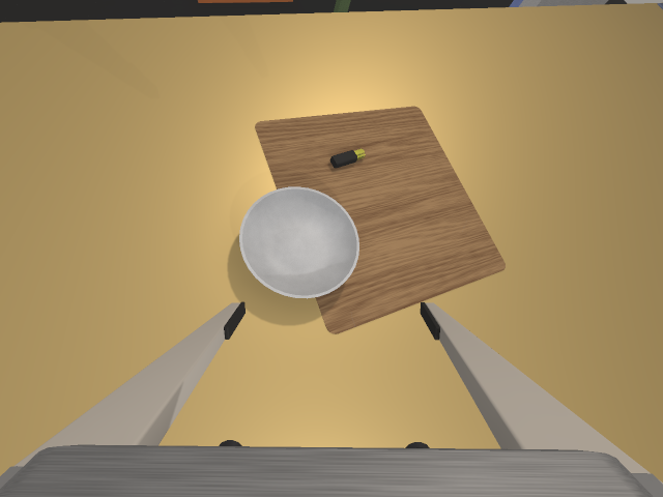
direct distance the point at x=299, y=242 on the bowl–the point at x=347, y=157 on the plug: 5.5 in.
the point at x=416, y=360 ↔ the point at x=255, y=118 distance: 14.5 in.
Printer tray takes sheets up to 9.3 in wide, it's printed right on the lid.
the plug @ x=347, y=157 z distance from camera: 16.3 in.
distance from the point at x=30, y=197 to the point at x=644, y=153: 39.9 in.
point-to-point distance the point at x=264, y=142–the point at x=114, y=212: 7.5 in.
